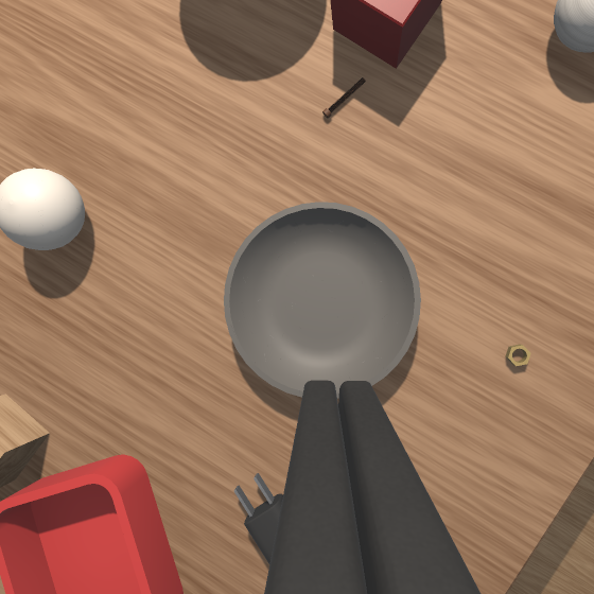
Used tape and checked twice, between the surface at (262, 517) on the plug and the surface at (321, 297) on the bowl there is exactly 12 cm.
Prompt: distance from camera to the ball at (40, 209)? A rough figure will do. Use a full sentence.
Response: The ball at (40, 209) sits 24 cm from the camera.

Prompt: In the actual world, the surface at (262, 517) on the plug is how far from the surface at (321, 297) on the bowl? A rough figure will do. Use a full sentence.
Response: The surface at (262, 517) on the plug and the surface at (321, 297) on the bowl are 12 cm apart.

